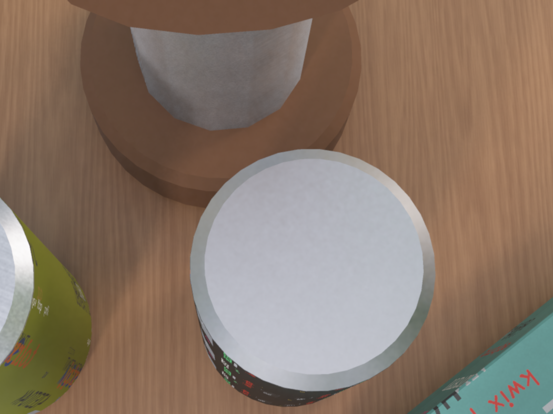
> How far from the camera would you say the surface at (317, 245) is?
Estimated at 256 mm.
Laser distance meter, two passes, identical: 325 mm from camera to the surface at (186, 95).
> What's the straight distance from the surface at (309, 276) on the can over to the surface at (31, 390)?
Straight line: 109 mm.
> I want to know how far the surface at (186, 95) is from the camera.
325 mm from the camera.
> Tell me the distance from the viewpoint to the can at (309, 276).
Depth: 254 mm.
